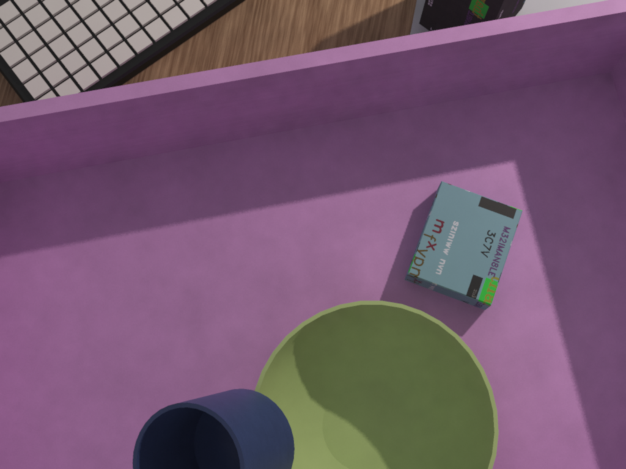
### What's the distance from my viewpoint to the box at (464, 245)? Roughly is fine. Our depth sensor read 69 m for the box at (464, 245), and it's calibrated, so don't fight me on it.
69 m can't be right. It looks like about 69 cm.

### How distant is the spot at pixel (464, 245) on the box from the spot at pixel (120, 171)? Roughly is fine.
~30 cm.

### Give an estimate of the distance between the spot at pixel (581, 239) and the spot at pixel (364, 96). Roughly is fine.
~22 cm.

